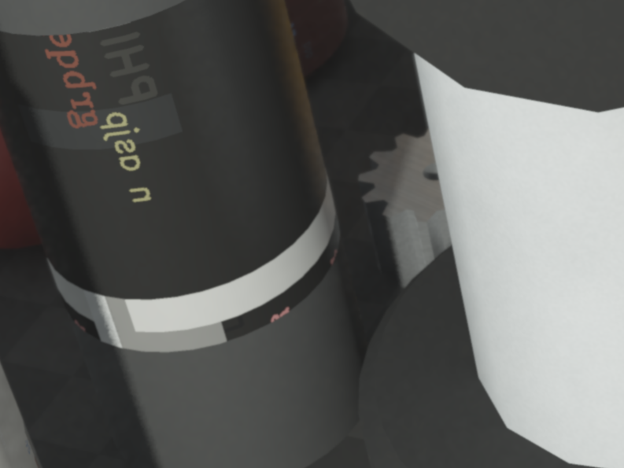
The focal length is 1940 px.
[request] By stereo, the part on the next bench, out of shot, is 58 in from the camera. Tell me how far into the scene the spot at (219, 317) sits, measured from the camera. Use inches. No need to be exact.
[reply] Around 15 in
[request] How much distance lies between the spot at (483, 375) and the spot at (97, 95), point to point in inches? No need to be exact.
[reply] Around 3 in
